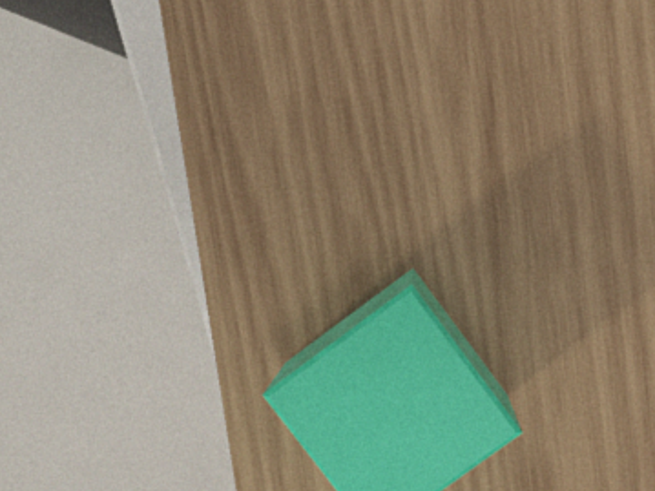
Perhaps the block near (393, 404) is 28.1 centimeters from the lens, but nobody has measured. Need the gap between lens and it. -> around 28.5 centimeters
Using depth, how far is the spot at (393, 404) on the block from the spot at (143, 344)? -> around 102.8 centimeters
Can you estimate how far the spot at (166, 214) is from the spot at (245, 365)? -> around 94.3 centimeters
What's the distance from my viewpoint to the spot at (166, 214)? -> around 126.7 centimeters
